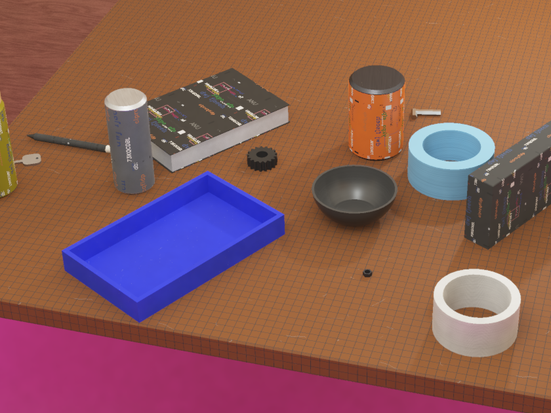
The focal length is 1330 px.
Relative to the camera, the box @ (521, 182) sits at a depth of 1.6m.
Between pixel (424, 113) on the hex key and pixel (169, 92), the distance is 0.36m.
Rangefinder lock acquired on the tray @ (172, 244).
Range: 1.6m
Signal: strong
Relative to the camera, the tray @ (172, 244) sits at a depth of 1.6m.
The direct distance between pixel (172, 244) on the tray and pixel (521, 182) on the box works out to 0.42m.
